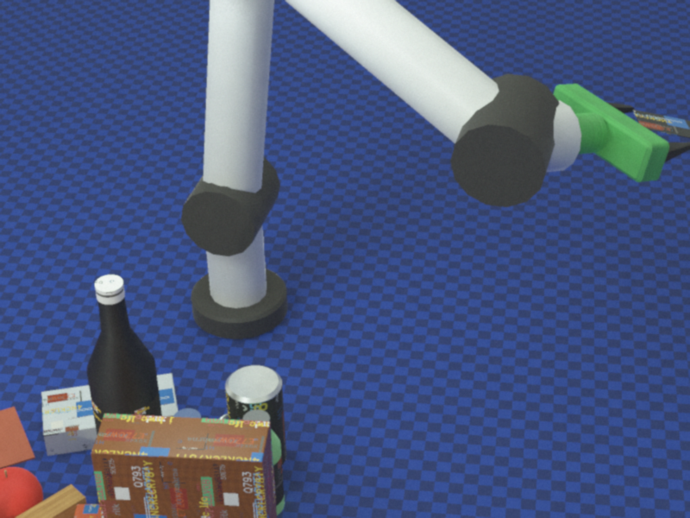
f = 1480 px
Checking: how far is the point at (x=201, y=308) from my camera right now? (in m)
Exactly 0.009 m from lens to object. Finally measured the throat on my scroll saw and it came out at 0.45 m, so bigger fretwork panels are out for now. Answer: Roughly 1.98 m. The 0.009 m figure must have the wrong number or unit.
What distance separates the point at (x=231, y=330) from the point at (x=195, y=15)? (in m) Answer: 0.97 m.
